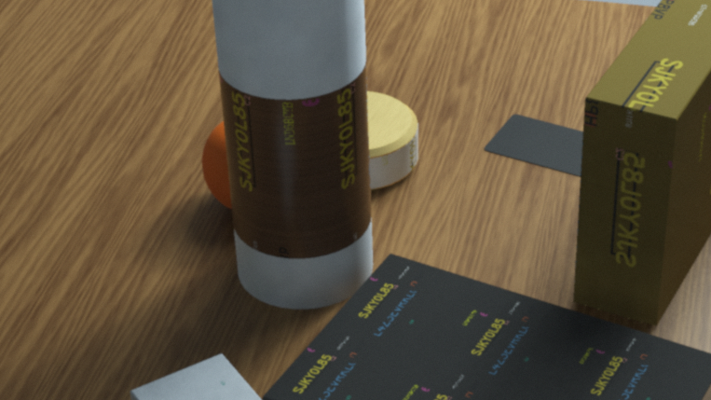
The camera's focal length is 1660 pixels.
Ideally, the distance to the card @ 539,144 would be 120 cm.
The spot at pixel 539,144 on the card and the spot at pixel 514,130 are 2.5 cm apart.
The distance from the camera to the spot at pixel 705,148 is 101.8 cm.
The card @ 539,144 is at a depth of 119.2 cm.
